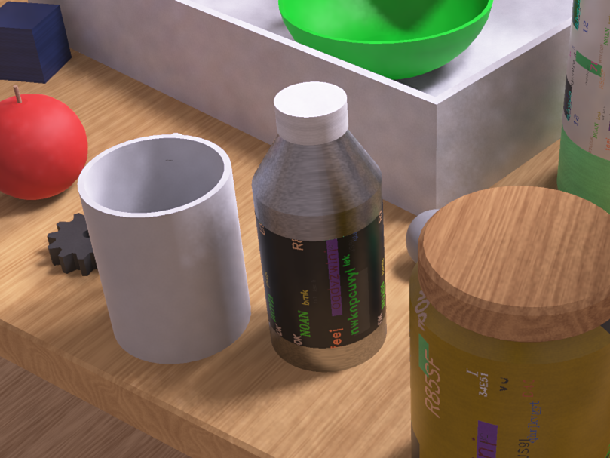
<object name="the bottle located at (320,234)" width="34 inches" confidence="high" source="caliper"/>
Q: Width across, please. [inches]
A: Roughly 2.2 inches. The 34 inches figure must have the wrong number or unit.
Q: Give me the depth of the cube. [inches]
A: 27.6 inches
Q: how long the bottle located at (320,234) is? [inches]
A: 5.3 inches
